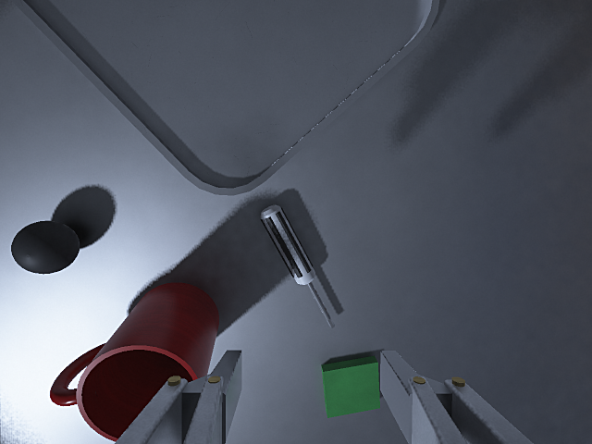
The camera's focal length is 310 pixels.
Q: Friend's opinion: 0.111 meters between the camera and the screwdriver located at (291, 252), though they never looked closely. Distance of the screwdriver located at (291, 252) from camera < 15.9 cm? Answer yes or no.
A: no
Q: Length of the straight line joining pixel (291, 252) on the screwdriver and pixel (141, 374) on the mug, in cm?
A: 15.5
